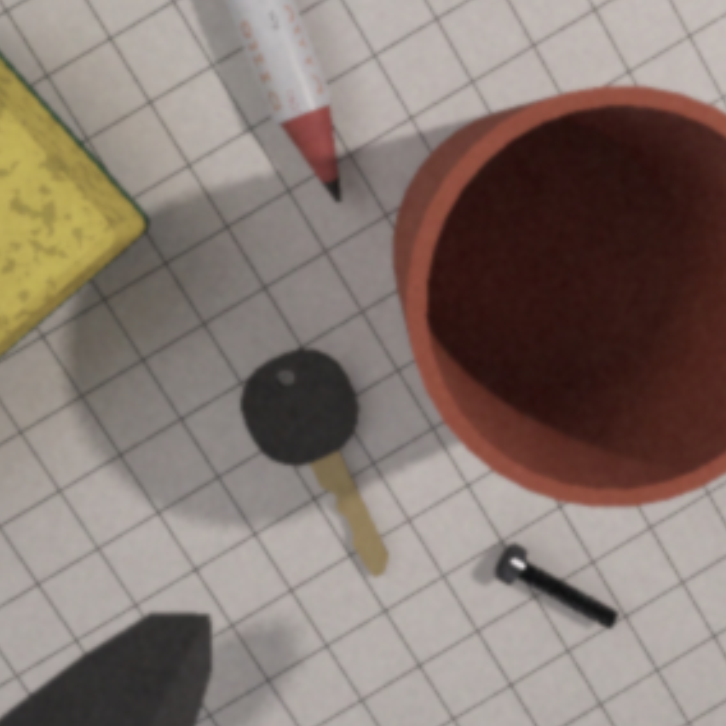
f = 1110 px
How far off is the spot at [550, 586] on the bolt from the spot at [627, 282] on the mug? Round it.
3 inches
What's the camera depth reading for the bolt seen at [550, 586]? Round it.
10 inches
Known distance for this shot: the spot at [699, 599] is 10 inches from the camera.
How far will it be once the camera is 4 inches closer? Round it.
6 inches
